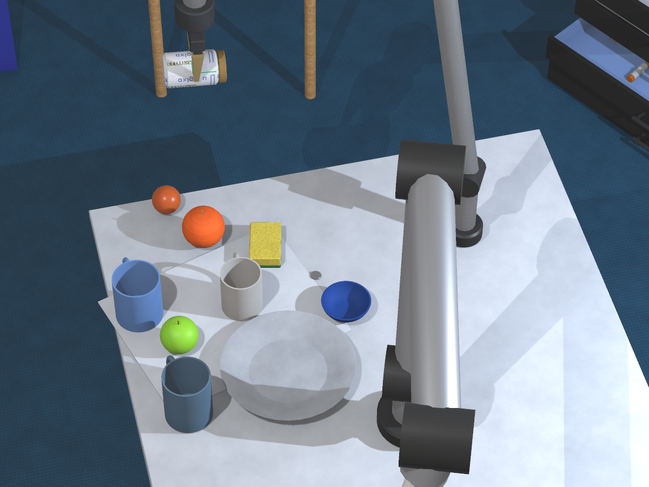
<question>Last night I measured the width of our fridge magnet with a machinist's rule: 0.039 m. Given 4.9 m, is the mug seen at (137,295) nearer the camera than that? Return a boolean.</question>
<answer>True</answer>
